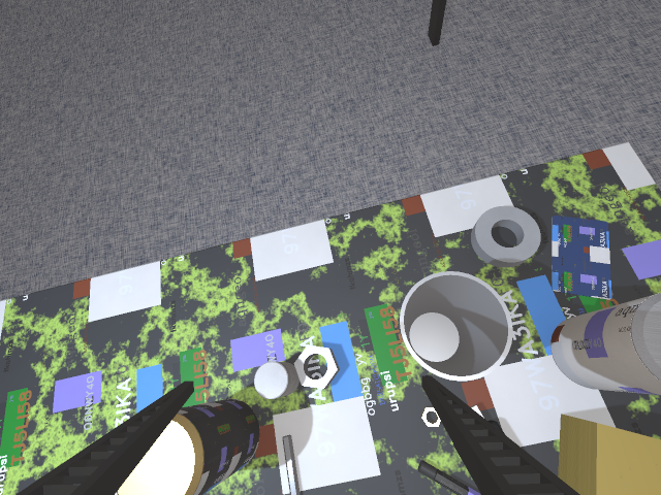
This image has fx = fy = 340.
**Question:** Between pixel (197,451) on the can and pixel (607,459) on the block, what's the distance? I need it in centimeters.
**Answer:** The segment joining pixel (197,451) on the can and pixel (607,459) on the block has a length of 29.5 centimetres.

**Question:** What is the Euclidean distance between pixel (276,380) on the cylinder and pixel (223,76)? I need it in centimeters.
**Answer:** Straight-line distance, pixel (276,380) on the cylinder to pixel (223,76): 195 centimetres.

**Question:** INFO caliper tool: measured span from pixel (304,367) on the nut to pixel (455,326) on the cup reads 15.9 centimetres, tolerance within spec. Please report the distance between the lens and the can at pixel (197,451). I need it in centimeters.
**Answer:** The camera is separated from the can at pixel (197,451) by 23 centimetres.

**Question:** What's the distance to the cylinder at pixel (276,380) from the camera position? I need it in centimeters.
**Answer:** The camera sees the cylinder at pixel (276,380) at a depth of 30.9 centimetres.

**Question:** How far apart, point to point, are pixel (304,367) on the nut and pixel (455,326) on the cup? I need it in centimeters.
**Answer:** The distance from pixel (304,367) on the nut to pixel (455,326) on the cup is 15.9 centimetres.

